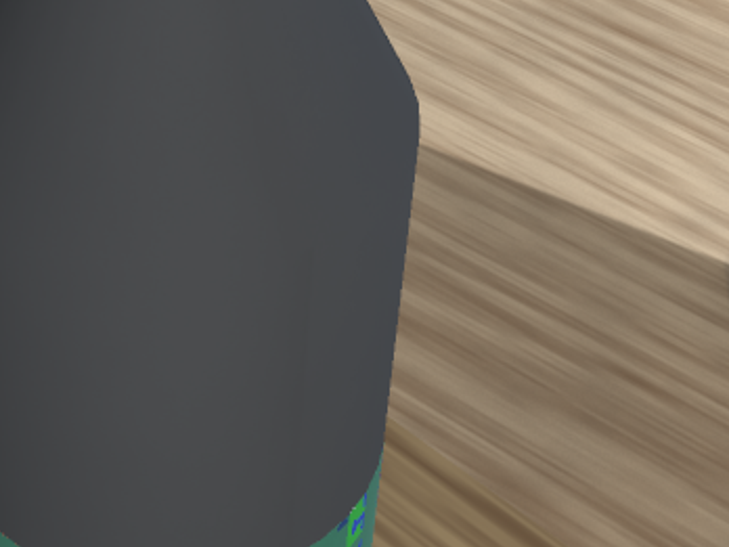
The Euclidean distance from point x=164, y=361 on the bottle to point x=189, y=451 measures 0.9 in.
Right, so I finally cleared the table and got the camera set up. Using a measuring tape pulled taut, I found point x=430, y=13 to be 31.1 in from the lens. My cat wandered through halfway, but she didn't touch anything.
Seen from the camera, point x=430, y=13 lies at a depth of 31.1 in.
